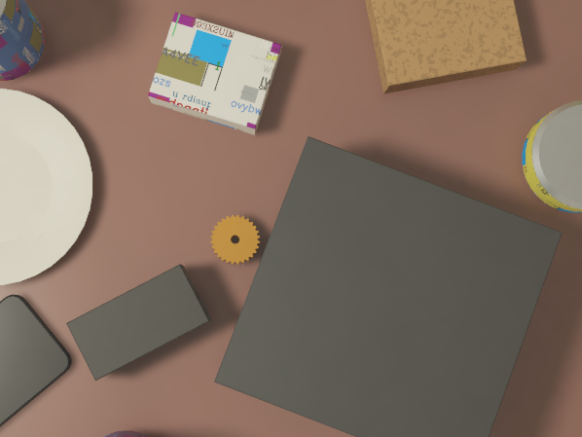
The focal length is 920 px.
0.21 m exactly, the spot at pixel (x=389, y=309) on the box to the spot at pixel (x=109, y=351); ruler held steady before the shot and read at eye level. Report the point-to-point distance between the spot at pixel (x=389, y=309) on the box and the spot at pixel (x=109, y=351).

The segment joining the spot at pixel (x=389, y=309) on the box and the spot at pixel (x=109, y=351) has a length of 0.21 m.

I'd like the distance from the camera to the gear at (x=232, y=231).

In camera coordinates, the gear at (x=232, y=231) has a depth of 0.72 m.

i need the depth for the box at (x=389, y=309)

The box at (x=389, y=309) is at a depth of 0.65 m.

